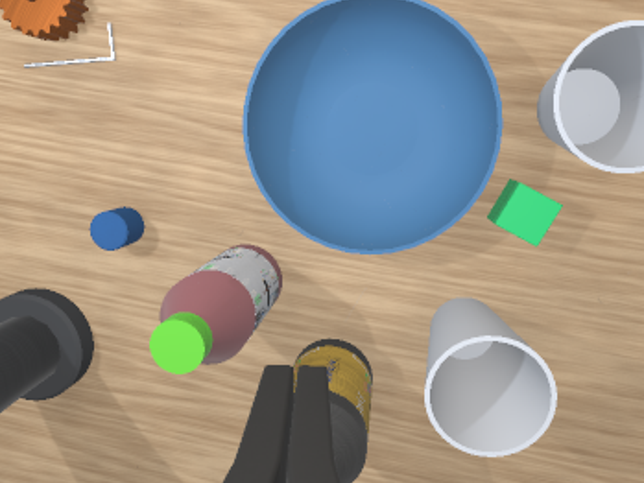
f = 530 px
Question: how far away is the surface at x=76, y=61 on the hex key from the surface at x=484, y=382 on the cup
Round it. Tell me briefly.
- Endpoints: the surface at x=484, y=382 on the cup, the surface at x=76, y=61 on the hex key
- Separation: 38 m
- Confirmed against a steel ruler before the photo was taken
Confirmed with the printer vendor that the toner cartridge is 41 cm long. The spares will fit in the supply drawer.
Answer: About 38 cm, going by the photo. Is 38 m a typo?

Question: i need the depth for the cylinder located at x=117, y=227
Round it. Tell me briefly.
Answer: About 39 cm.

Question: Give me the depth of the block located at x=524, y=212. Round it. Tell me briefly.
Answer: The block located at x=524, y=212 sits about 35 cm away.

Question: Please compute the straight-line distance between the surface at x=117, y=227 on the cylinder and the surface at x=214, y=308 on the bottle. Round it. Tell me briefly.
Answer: I get 13 cm.

